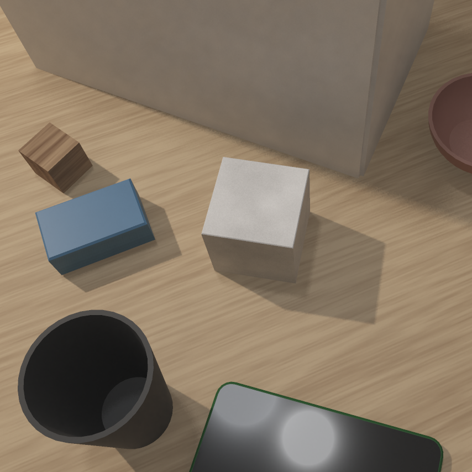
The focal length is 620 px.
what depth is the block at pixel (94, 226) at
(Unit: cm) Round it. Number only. 45
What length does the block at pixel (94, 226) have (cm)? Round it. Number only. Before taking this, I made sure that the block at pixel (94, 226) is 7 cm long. 7
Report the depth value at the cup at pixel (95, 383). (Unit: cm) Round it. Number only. 38
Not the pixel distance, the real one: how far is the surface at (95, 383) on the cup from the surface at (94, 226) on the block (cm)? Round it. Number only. 11
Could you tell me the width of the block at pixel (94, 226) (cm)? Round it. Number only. 5
